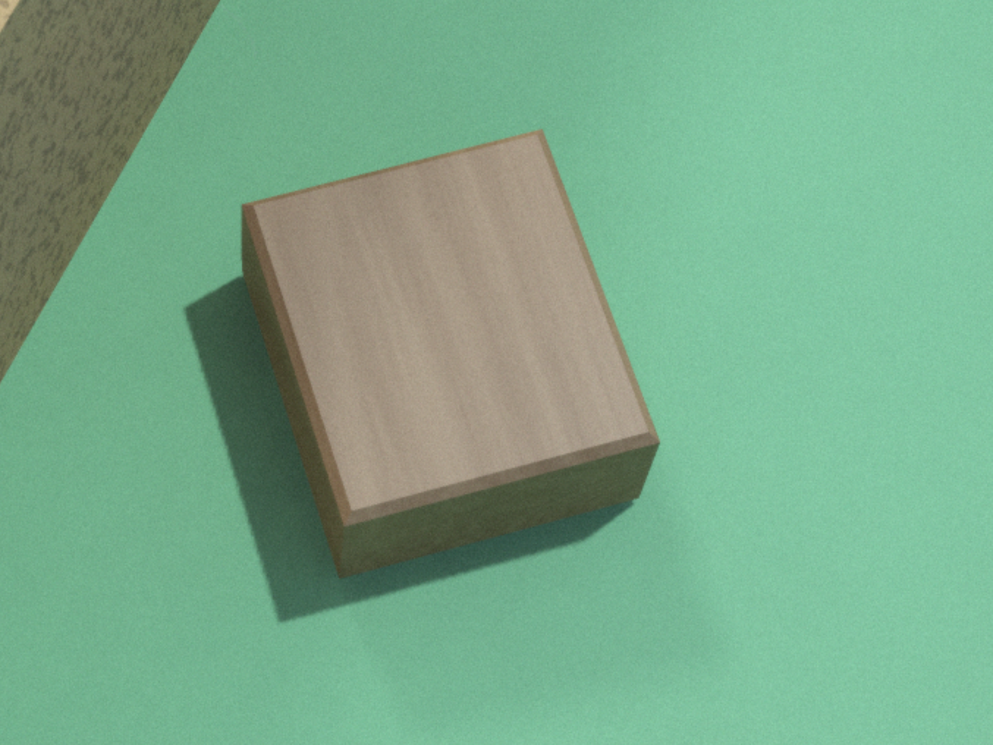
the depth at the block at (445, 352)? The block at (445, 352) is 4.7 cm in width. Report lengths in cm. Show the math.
Real span ~ 4.7 cm, as given
Opposite edges: (283, 401), (604, 299)
Span in pixels = sqrt((604 - 283)**2 + (401 - 299)**2) = 337 px
Focal length ~ 2550 px
Depth = focal length * real span / span in pixels = 2550 * 4.7 / 337 = 35.6 cm
